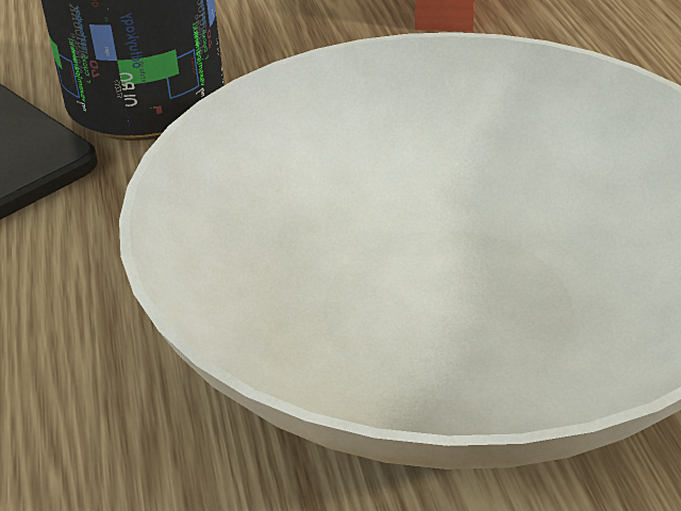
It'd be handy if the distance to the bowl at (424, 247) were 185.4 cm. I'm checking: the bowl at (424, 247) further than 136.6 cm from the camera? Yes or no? no
